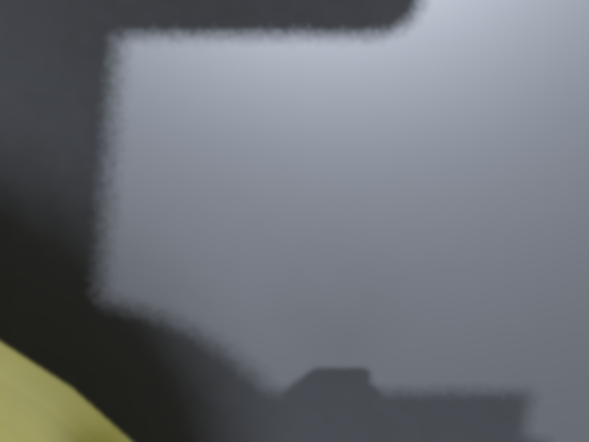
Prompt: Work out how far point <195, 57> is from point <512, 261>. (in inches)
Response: 1.9 inches

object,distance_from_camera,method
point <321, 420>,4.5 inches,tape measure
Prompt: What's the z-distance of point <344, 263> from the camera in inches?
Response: 4.1 inches

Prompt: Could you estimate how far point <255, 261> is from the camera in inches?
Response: 4 inches

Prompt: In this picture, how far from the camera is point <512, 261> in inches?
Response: 4.1 inches

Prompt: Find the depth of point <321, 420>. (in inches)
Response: 4.5 inches

